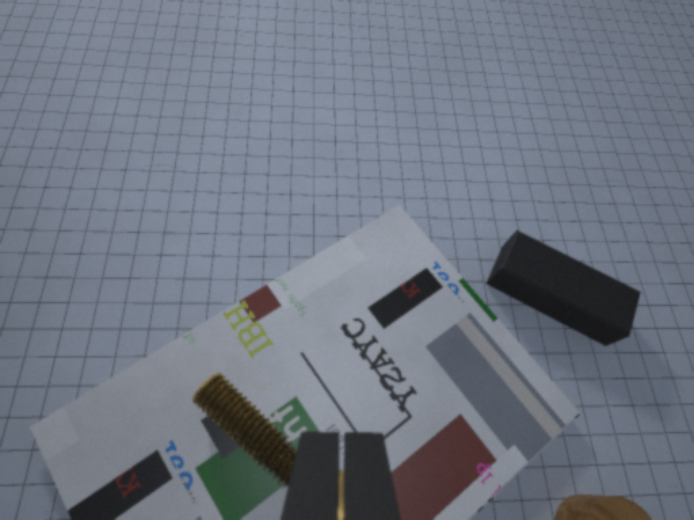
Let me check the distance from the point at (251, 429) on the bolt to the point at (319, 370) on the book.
4.2 centimetres.
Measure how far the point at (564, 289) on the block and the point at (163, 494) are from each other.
20.1 centimetres.
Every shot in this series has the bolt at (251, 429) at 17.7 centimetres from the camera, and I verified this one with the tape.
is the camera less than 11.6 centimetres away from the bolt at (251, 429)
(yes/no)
No.
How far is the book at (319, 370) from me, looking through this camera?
20.7 centimetres.
